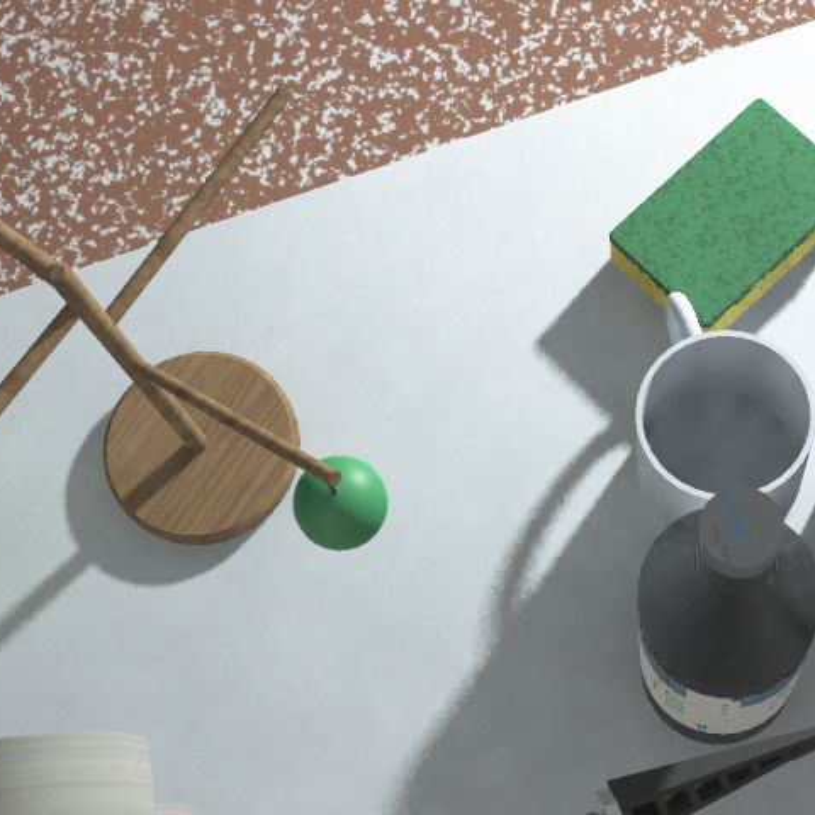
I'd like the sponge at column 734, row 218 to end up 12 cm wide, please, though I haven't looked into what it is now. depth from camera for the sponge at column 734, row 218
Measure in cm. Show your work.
Actual size ≈ 7.9 cm
Edges: (683, 166), (784, 274)
Apparent size = √((784 − 683)² + (274 − 166)²) = 148 px
Focal length ≈ 1860 px
Depth = focal length × actual size / apparent size = 1860 × 7.9 / 148 = 99.3 cm
